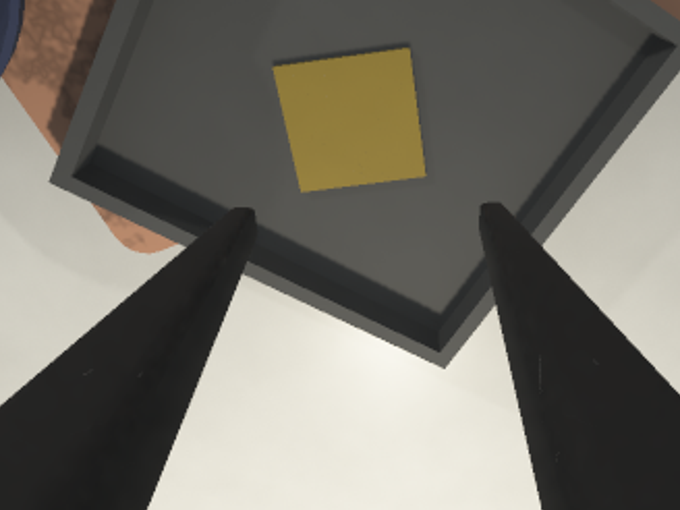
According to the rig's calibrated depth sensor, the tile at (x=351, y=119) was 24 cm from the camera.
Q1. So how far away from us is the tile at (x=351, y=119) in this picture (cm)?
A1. 24 cm

